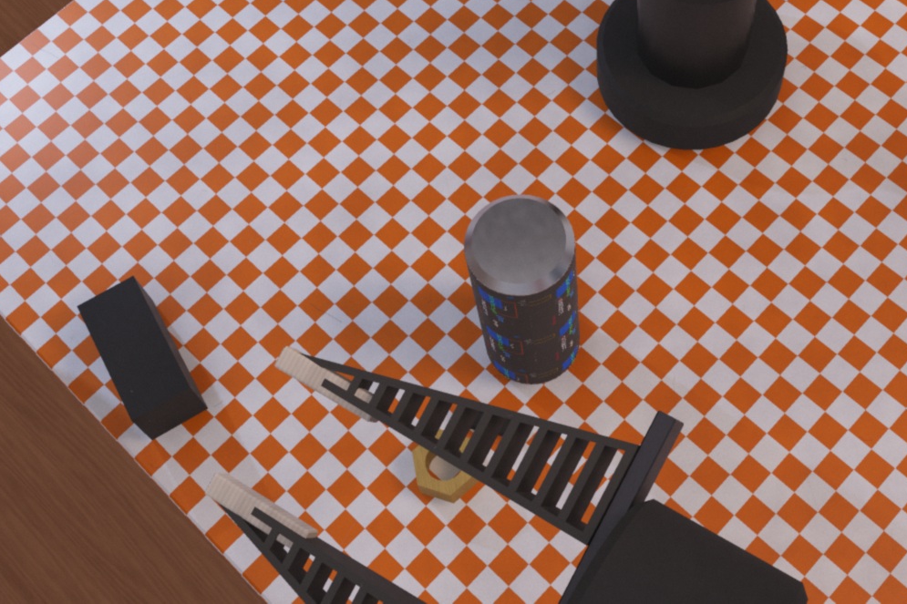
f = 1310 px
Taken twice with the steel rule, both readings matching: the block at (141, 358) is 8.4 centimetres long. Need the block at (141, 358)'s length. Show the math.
Real size ≈ 8.4 cm (from the question)
No estimate is needed, so the answer is 8.4 cm.
